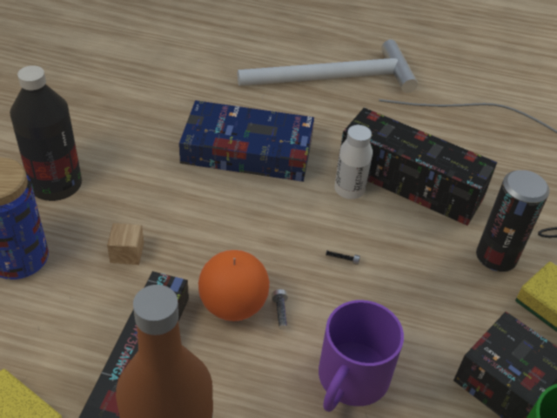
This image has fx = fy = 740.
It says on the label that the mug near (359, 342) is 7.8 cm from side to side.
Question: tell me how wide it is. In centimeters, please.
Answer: 7.8 cm.

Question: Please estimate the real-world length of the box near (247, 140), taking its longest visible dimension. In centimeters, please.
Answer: Roughly 17.5 cm.

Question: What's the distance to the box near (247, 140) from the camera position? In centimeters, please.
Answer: Roughly 101.9 cm.

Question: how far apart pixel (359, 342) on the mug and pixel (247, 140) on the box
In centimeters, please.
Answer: Roughly 33.3 cm.

